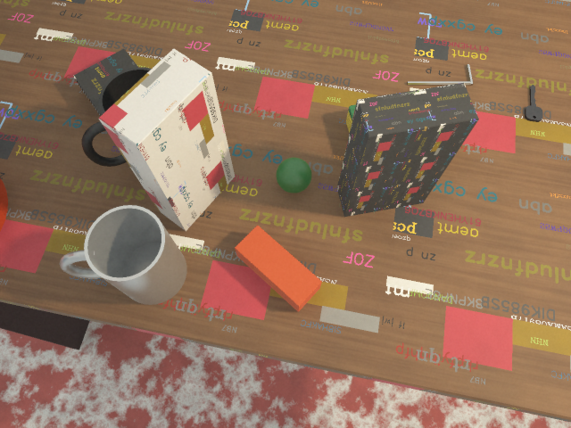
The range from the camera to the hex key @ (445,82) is 588 mm.
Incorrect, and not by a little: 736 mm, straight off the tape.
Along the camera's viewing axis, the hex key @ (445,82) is 736 mm out.
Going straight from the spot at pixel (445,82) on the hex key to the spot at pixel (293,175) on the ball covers 308 mm.
